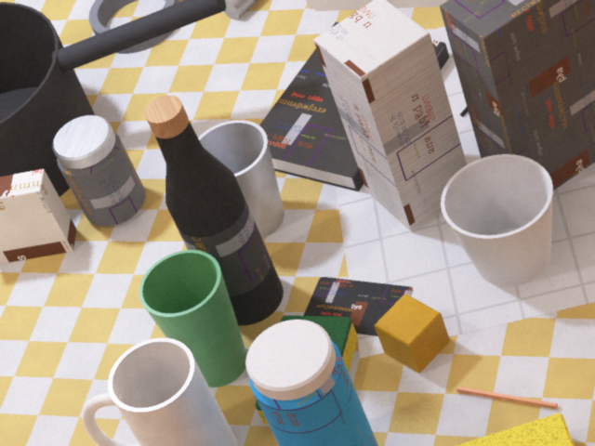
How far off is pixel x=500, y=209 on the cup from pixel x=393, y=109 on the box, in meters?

0.13

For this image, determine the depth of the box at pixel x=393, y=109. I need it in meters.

1.32

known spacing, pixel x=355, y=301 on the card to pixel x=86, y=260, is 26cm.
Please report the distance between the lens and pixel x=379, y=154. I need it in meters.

1.29

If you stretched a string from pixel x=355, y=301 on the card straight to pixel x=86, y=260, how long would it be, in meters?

0.26

